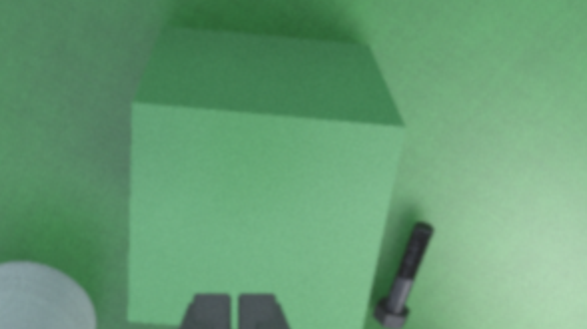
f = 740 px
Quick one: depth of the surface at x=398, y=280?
around 216 mm
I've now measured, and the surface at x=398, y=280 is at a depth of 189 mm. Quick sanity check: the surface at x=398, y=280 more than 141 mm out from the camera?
yes
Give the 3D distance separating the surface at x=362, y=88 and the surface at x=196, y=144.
around 35 mm
